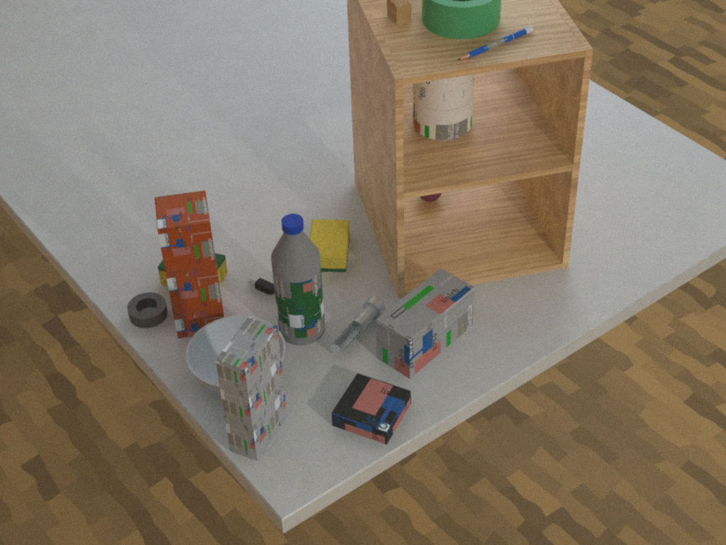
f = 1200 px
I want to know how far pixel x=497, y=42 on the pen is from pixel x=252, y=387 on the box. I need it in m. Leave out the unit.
0.56
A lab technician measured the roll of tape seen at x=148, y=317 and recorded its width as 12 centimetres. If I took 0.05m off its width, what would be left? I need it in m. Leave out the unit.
0.07
